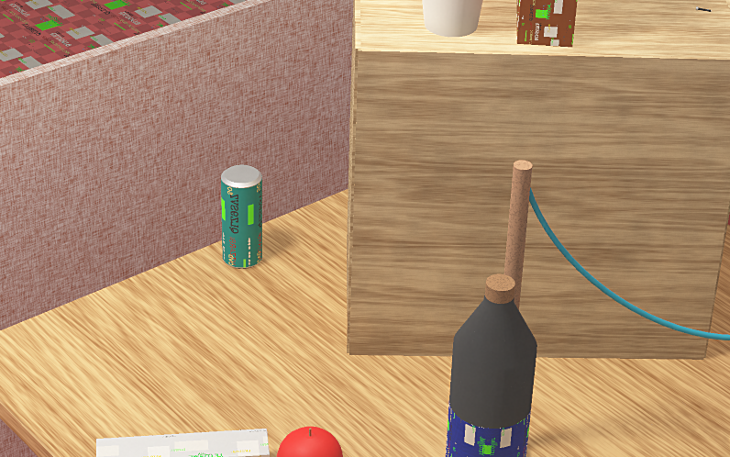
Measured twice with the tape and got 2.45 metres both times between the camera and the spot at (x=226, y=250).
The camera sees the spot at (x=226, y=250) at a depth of 2.45 metres.
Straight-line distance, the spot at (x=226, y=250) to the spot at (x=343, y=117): 0.63 metres.
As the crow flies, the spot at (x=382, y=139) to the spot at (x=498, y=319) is 0.34 metres.
